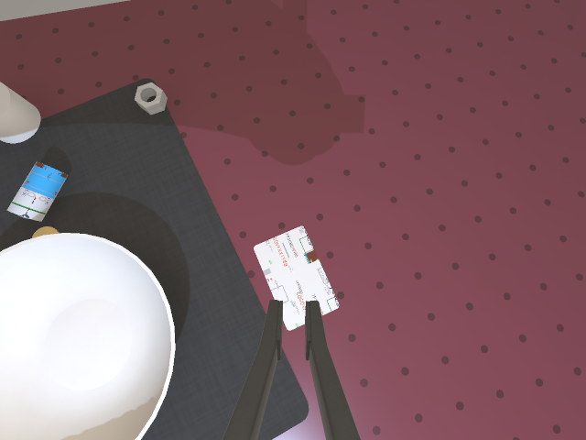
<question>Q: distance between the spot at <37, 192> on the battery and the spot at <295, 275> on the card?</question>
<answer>24.7 centimeters</answer>
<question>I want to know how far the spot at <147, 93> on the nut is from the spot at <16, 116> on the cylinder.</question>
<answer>11.9 centimeters</answer>
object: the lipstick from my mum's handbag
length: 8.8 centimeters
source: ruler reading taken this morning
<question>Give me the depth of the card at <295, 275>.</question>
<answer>28.5 centimeters</answer>
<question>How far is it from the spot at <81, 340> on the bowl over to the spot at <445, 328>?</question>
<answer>33.2 centimeters</answer>
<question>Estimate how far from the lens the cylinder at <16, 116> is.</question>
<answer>28.3 centimeters</answer>
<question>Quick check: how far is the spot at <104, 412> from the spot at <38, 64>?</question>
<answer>35.9 centimeters</answer>
